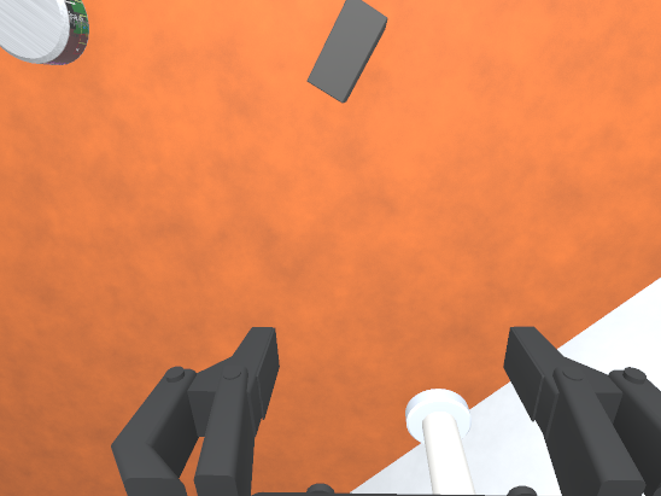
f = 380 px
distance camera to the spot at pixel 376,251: 44.6 centimeters
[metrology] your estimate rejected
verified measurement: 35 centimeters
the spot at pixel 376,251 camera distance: 35 centimeters
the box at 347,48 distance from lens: 24.5 centimeters
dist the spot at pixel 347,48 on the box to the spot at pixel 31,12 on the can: 22.8 centimeters
